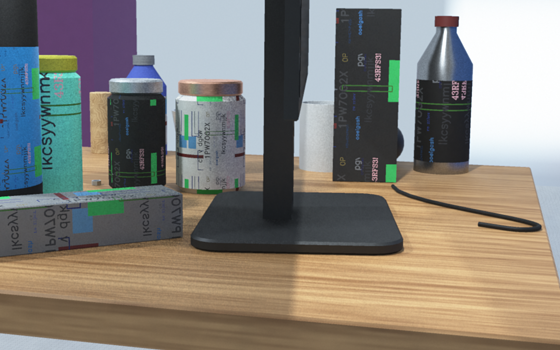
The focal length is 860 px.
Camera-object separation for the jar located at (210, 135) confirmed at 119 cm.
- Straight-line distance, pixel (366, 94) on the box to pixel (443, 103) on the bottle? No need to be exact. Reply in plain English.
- The 3D distance between pixel (366, 94) on the box and pixel (443, 103) on the bottle comes to 16 cm.
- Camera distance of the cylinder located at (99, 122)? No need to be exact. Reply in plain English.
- The distance between the lens and the cylinder located at (99, 122) is 161 cm.
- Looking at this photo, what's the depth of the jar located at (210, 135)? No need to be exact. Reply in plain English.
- The range from the camera to the jar located at (210, 135) is 119 cm.
